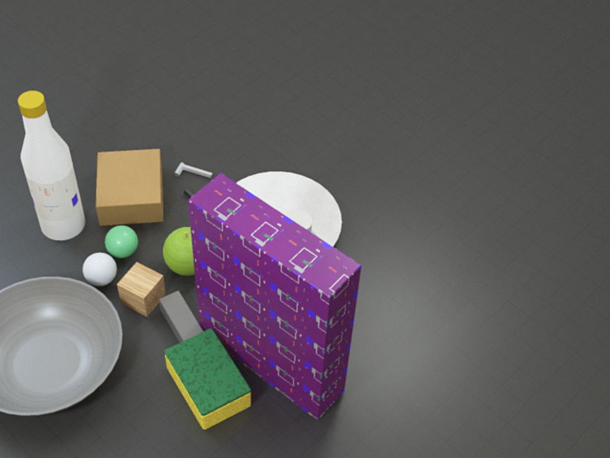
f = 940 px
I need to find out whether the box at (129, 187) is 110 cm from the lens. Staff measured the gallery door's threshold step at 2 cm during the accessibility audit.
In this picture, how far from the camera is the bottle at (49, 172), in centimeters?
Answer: Maybe 117.4 cm.
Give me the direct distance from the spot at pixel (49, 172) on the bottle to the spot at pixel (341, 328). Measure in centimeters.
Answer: My estimate is 43.2 cm.
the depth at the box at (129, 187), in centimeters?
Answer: Roughly 128.7 cm from the viewpoint.
